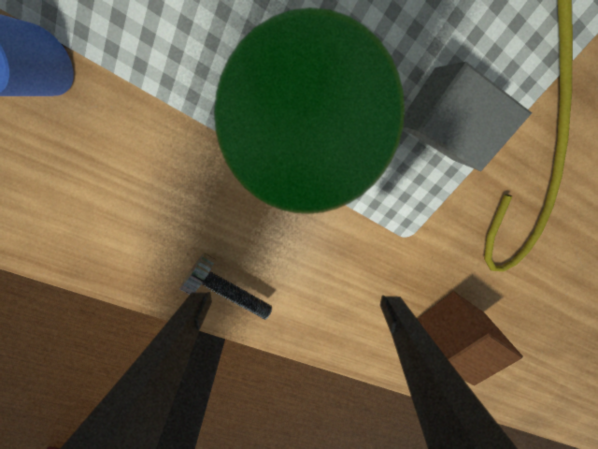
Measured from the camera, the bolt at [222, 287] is 17.5 centimeters away.
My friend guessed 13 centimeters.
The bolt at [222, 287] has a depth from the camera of 17.5 centimeters.
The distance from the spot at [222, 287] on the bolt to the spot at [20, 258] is 15.2 centimeters.
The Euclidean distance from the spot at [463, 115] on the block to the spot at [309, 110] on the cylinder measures 9.4 centimeters.
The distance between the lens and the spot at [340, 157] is 6.8 centimeters.
